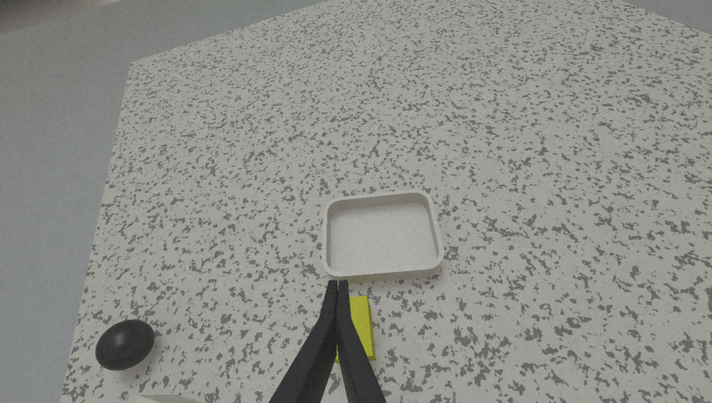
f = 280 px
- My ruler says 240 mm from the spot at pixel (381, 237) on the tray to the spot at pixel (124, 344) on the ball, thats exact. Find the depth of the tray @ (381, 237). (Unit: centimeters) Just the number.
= 29
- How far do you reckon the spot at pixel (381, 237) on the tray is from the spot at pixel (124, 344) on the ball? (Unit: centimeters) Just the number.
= 24
